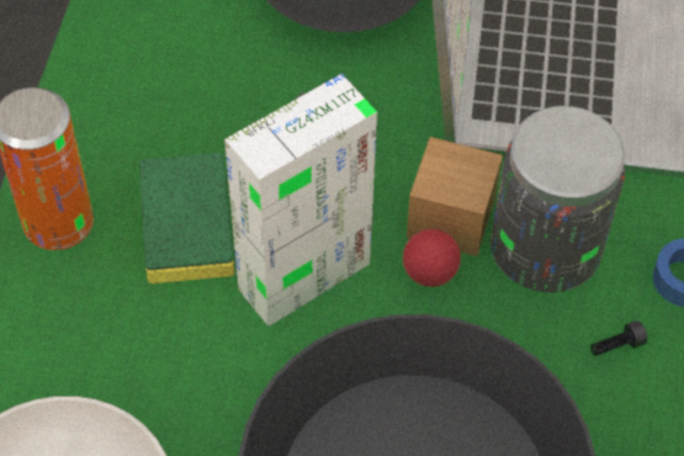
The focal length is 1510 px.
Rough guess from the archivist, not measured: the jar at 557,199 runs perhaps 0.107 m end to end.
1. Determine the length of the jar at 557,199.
0.14 m.
